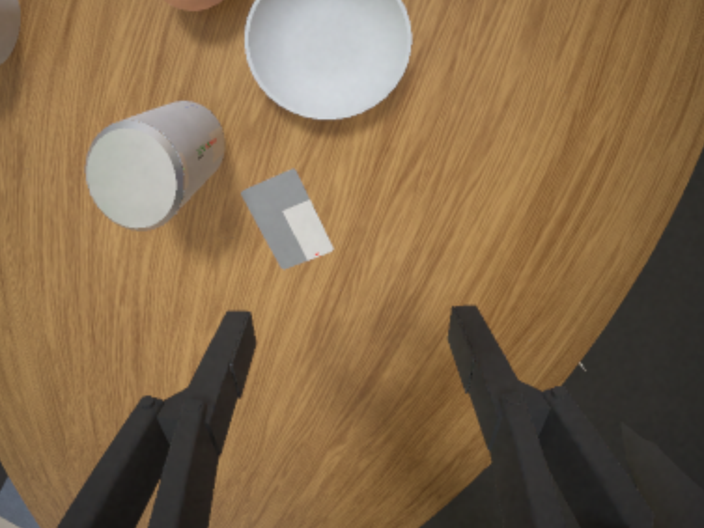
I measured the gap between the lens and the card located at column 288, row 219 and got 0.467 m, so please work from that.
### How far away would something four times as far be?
1.868 m

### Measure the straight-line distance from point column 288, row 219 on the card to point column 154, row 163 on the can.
0.203 m

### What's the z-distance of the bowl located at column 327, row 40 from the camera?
0.366 m

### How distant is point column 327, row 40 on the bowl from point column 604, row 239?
0.461 m

